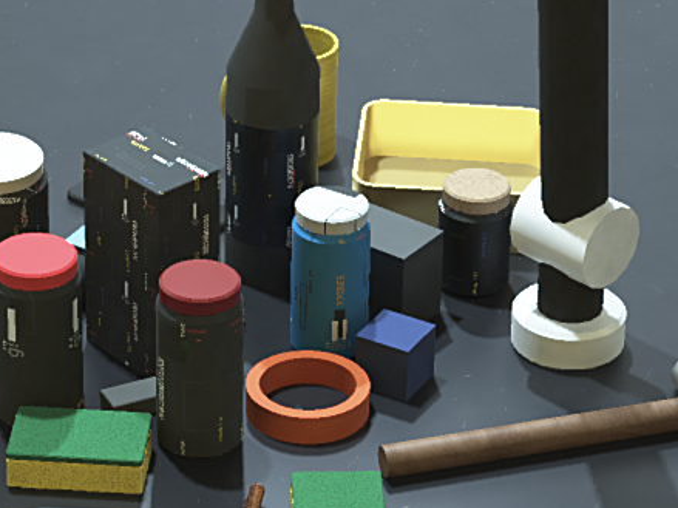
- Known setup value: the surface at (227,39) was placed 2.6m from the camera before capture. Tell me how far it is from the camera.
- 2.6m.
